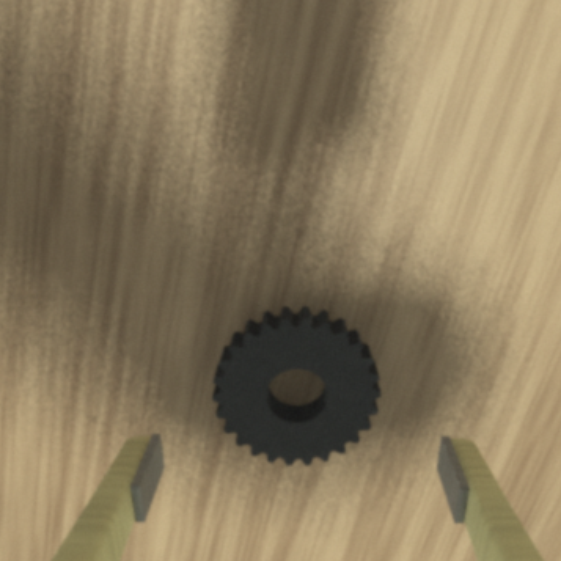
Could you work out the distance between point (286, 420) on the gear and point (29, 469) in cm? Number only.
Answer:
7.5
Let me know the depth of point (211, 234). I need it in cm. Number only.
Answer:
12.9
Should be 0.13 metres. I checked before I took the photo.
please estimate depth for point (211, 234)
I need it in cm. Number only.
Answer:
13
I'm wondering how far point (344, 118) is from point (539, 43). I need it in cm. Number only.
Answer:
4.4
